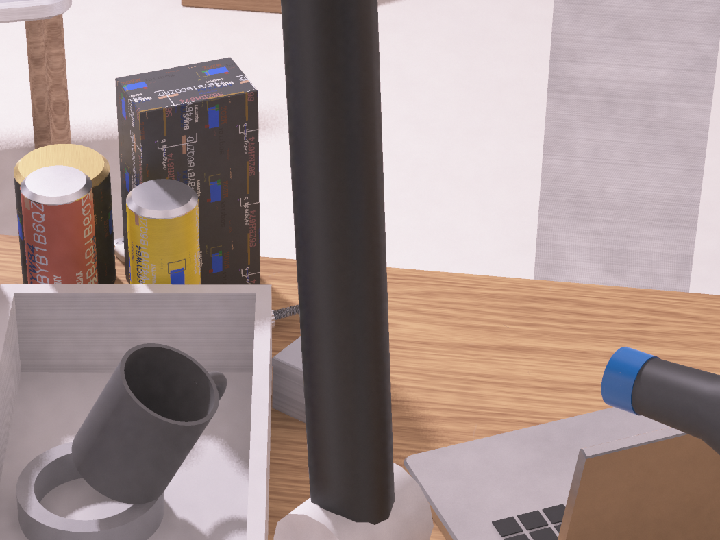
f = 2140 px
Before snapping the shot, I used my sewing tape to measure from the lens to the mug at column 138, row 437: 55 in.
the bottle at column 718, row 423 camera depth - 39 in
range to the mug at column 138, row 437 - 55 in
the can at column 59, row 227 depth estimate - 62 in
